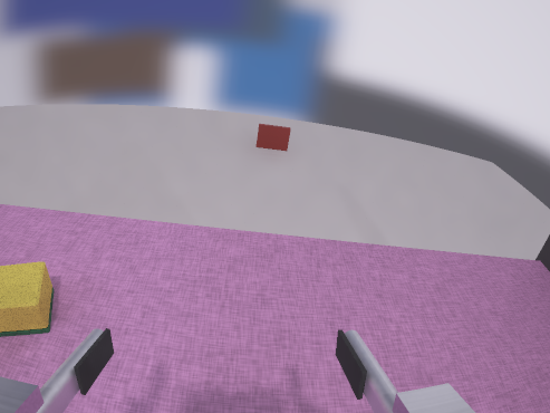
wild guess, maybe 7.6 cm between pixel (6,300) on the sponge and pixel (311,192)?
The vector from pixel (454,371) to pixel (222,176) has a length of 251.9 cm.
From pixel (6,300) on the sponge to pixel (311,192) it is 253.3 cm.
